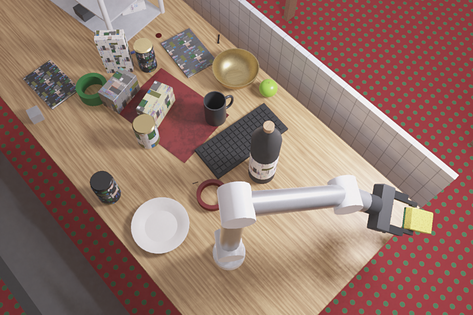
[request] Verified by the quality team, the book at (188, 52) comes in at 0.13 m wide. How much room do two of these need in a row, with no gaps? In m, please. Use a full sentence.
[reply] That would be 0.26 m.
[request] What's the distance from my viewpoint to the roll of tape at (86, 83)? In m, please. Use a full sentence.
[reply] Seen from the camera, the roll of tape at (86, 83) lies at a depth of 1.61 m.
